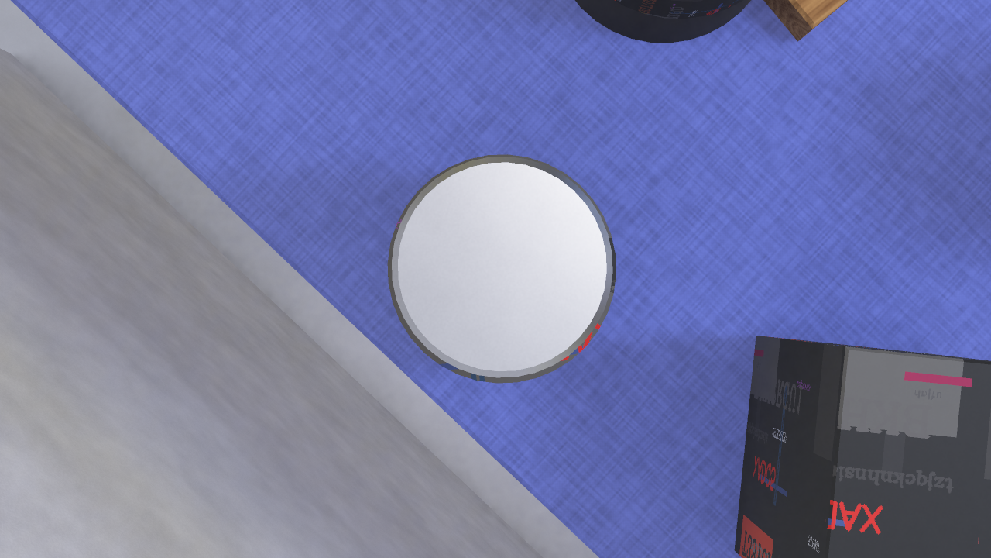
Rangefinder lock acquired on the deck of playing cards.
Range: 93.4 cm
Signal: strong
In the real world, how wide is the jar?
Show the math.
Depth ≈ 35.2 cm
Edges: (400, 217), (603, 319)
Span in pixels = √((603 - 400)² + (319 - 217)²) = 227 px
Focal length ≈ 1180 px
True span = depth · span in pixels / focal length = 35.2 · 227 / 1180 = 6.8 cm
